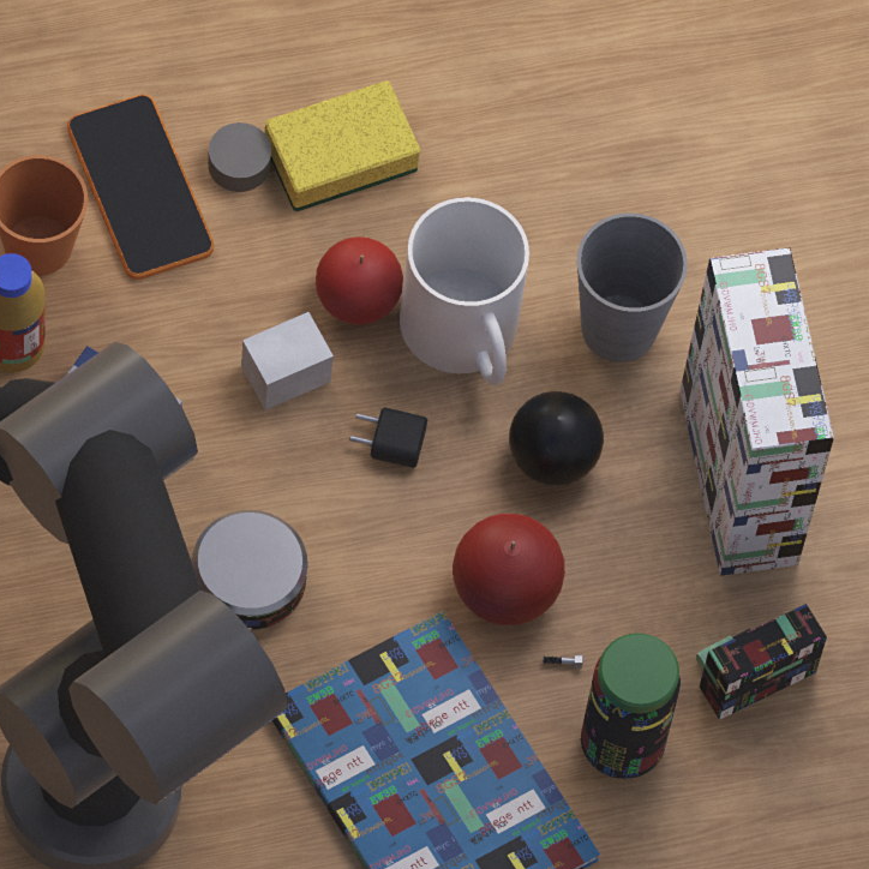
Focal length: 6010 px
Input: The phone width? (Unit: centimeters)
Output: 7 cm
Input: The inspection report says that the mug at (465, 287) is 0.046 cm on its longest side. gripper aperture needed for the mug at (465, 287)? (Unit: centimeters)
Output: 9 cm
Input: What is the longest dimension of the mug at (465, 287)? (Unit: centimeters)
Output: It looks closer to 14 cm, so I'd double-check that 0.046 cm.
